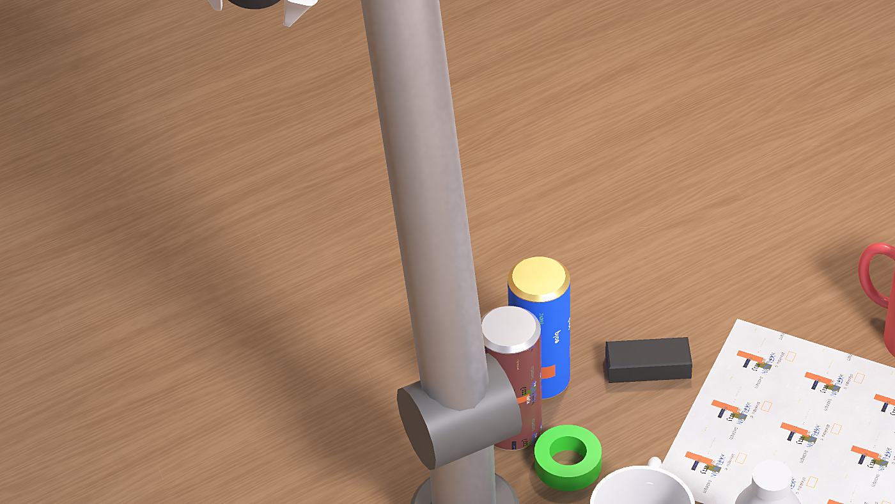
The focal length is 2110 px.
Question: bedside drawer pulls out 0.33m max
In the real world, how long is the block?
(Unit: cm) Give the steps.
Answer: Distance ≈ 186.0 cm
Edges: (606, 362), (690, 357)
Size in the image = √((690 - 606)² + (362 - 357)²) = 84 px
Actual size = distance × size in the image / focal length = 186.0 × 84 / 2110 = 7.4 cm
